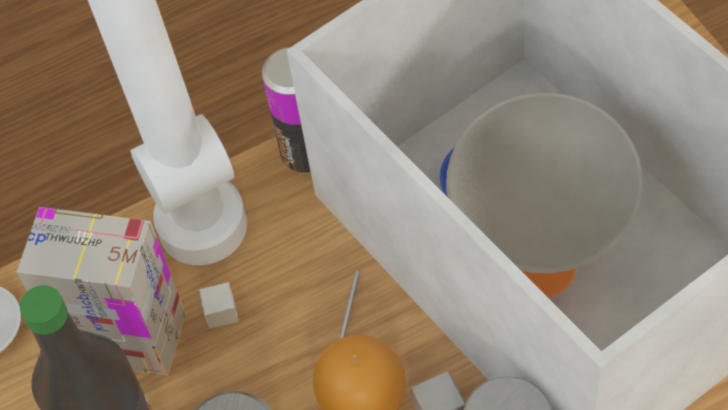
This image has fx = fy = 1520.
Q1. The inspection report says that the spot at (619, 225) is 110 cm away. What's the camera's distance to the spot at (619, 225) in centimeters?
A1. 110 cm

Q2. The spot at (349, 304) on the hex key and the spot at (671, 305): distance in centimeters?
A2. 30.5 cm

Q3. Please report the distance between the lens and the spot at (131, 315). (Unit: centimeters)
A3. 107.9 cm

